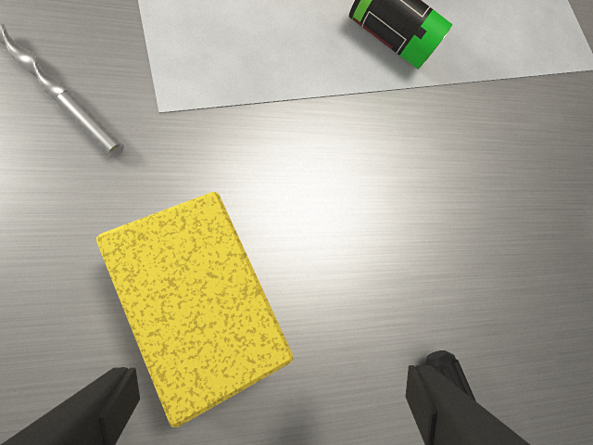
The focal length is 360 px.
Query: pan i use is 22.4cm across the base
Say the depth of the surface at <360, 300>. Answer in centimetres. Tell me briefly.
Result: Relative to the camera, the surface at <360, 300> sits at a depth of 20.6cm.
